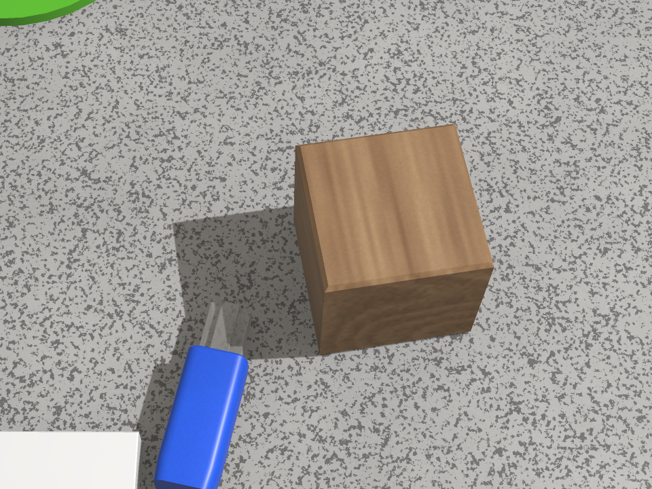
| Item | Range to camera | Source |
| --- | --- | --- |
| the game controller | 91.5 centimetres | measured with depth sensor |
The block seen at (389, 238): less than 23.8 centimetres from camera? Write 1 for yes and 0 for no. 0
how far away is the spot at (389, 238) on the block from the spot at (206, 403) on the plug 6.6 centimetres
